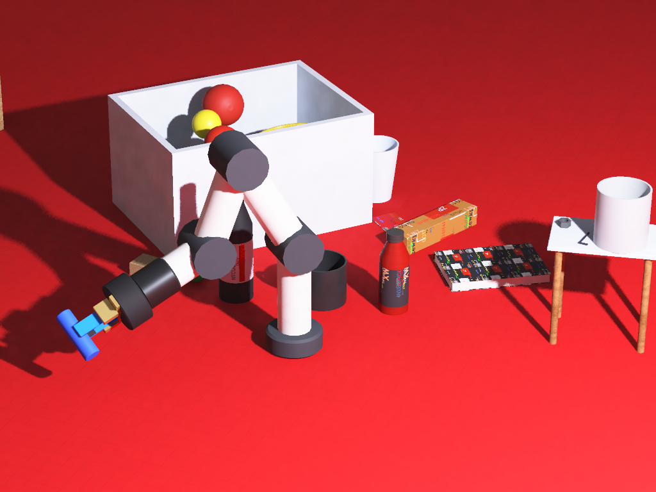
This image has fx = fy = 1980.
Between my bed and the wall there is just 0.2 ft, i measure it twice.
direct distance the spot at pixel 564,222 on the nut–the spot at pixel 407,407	1.4 ft
